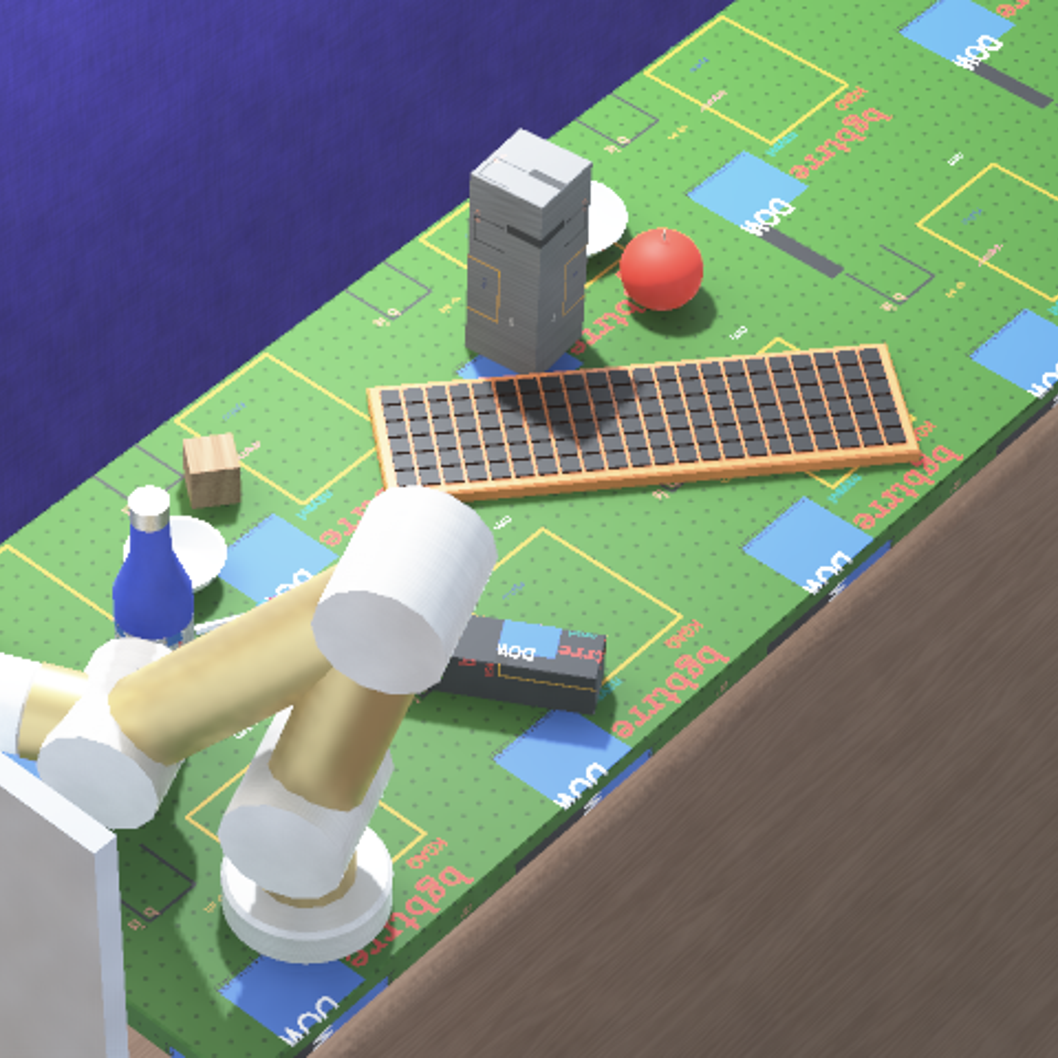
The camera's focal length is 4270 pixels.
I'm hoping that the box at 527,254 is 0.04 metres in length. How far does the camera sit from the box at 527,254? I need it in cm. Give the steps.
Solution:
True size ≈ 20.5 cm
Opposite edges: (520, 373), (533, 135)
Apparent size = √((533 - 520)² + (373 - 135)²) = 238 px
Distance = focal length · true size / apparent size = 4270 · 20.5 / 238 = 367.8 cm
